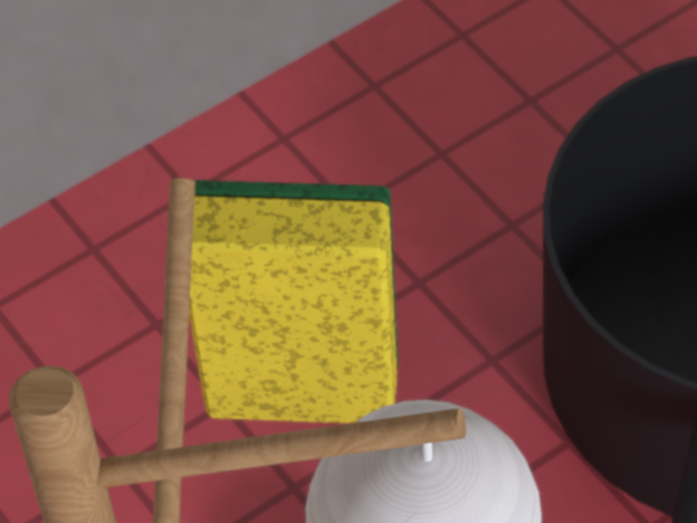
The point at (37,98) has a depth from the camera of 2.406 metres.
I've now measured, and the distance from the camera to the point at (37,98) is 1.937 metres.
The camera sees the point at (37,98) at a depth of 1.937 metres.
